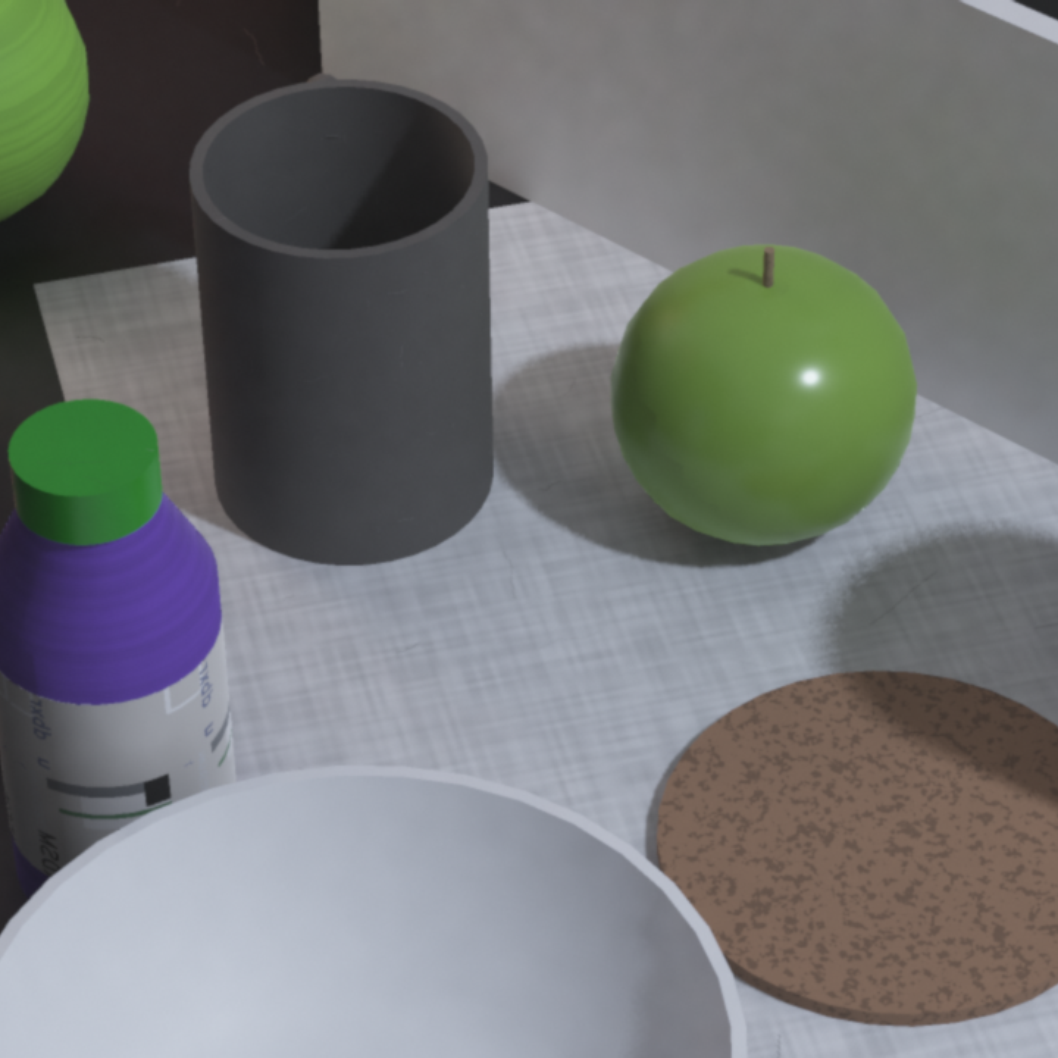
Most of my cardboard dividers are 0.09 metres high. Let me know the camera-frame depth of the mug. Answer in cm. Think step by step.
Actual span ≈ 6.7 cm
Edge pixels: (201, 322), (489, 316)
Span in pixels = √((489 − 201)² + (322 − 316)²) = 288 px
Focal length ≈ 3890 px
Depth = focal length × actual span / span in pixels = 3890 × 6.7 / 288 = 90.5 cm
